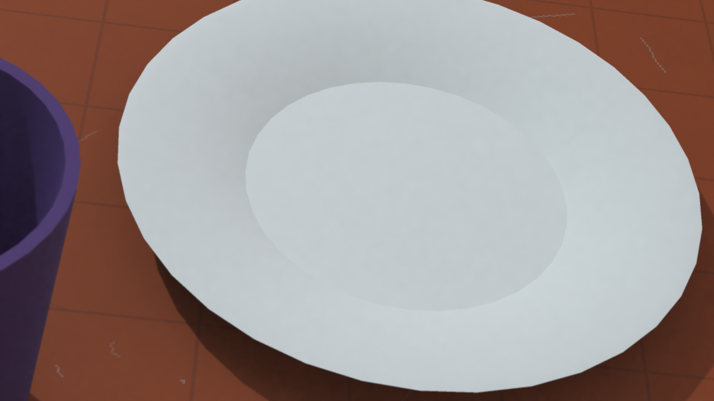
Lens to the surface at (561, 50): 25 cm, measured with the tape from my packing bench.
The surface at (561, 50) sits 25 cm from the camera.
